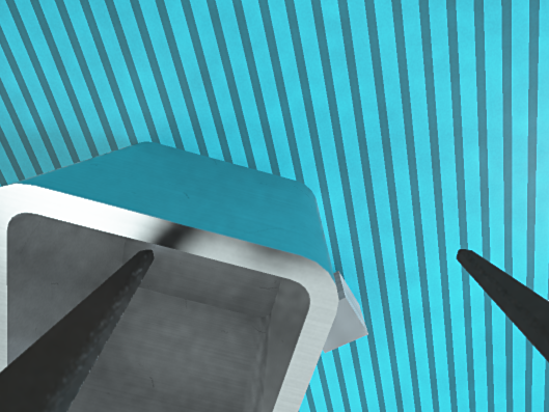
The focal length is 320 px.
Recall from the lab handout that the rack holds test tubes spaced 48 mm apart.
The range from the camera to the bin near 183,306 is 159 mm.
